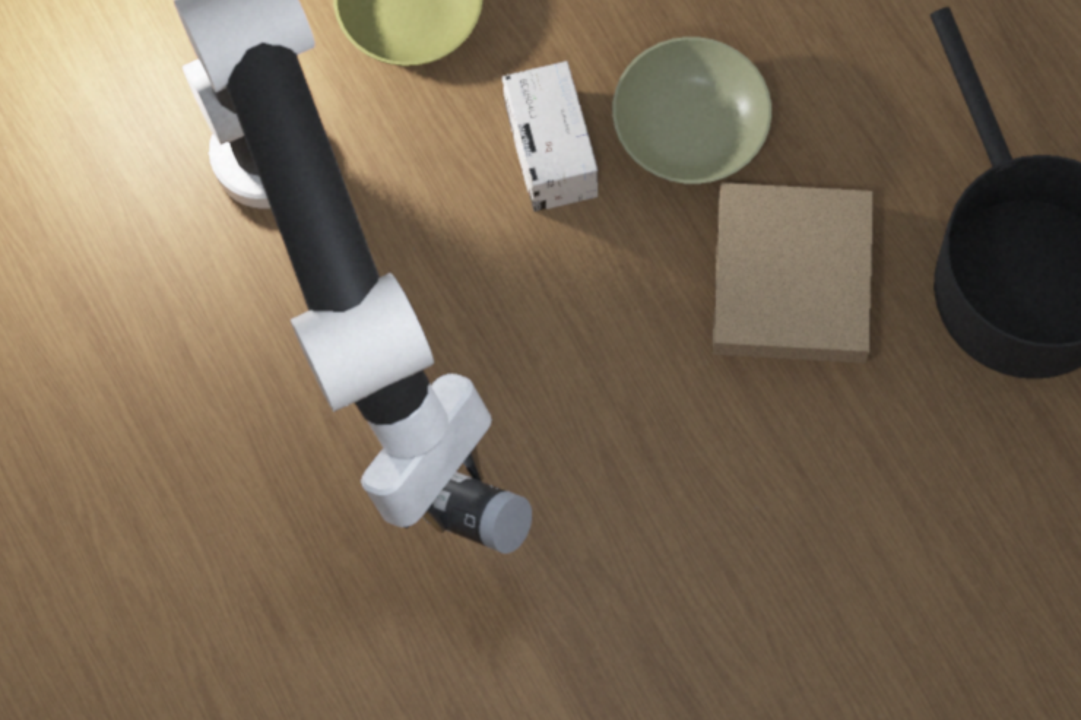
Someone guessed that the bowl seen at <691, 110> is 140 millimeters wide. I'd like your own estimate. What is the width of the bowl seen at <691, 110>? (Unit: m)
The bowl seen at <691, 110> measures 0.16 metres across.
